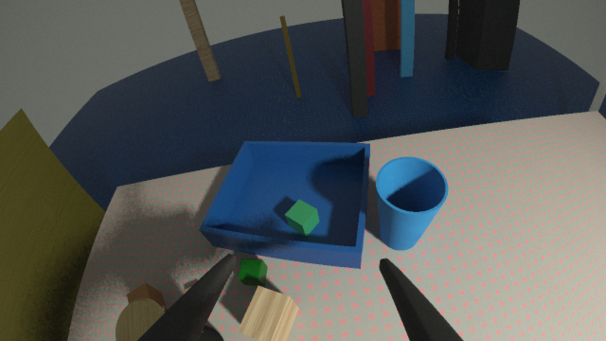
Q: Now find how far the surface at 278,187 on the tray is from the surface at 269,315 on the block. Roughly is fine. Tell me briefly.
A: Estimated: 22 cm.
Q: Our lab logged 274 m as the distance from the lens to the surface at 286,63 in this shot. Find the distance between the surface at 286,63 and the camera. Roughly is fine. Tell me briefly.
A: 274 m can't be right. It looks like about 274 cm.
